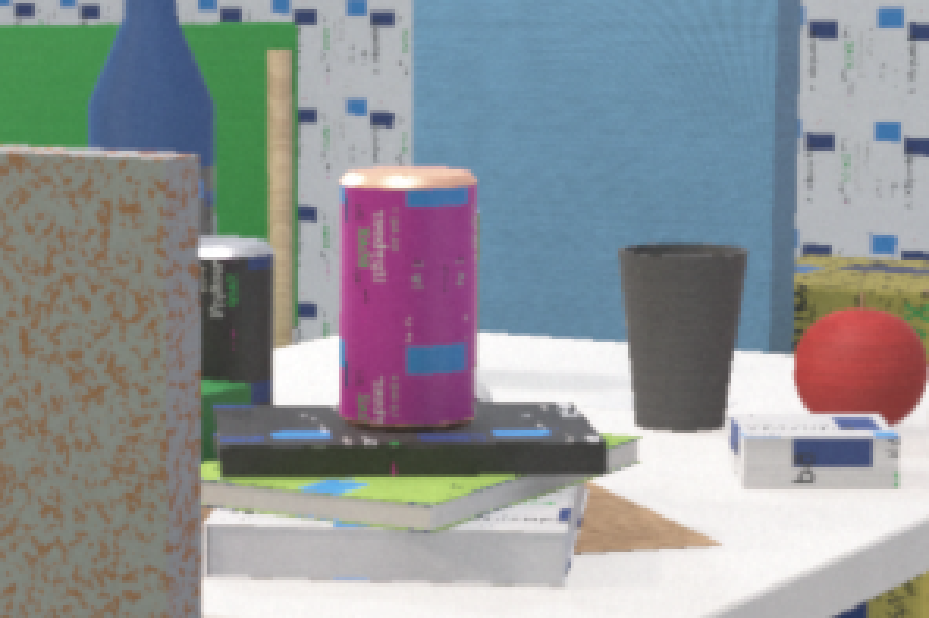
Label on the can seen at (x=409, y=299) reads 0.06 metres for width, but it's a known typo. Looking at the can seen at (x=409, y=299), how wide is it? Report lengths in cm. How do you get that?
Depth ≈ 157.7 cm
Opposite edges: (340, 299), (475, 299)
Size in pixels = 475 - 340 = 135 px
Focal length ≈ 3300 px
Actual size = depth * size in pixels / focal length = 157.7 * 135 / 3300 = 6.5 cm
